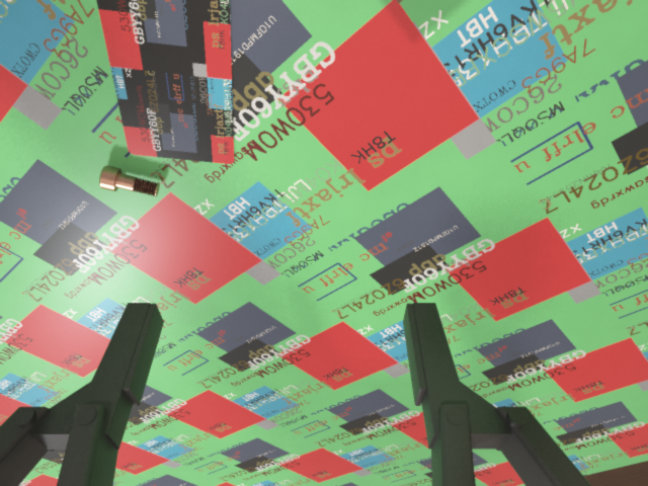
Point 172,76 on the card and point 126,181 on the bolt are 6.3cm apart.
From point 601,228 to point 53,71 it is 29.9cm.
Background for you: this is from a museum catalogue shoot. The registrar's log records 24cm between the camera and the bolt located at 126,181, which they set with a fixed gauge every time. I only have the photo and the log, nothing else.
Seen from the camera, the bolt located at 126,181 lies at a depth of 24cm.
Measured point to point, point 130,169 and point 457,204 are 18cm apart.
